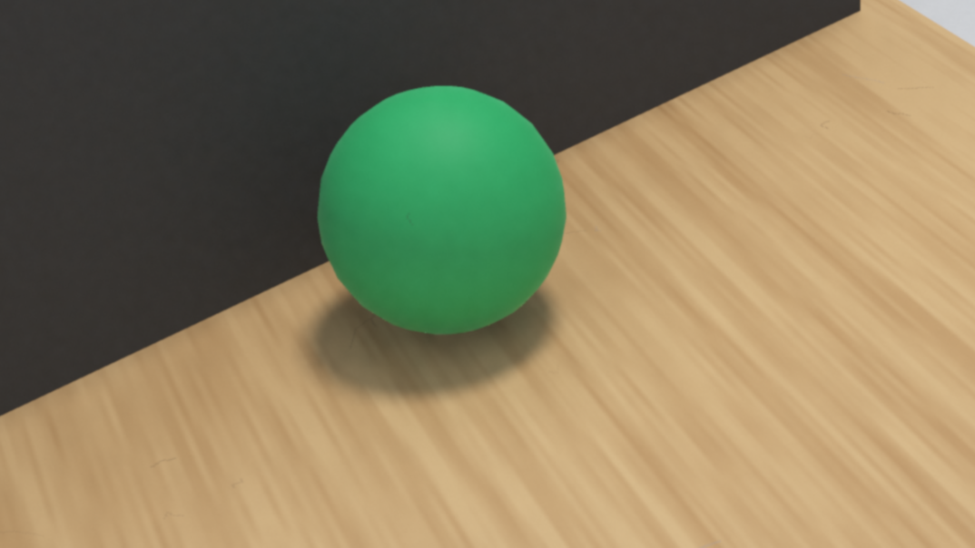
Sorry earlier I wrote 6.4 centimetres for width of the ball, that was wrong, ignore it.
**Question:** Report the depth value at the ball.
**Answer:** ~28.9 centimetres

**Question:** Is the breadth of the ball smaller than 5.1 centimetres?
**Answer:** Yes

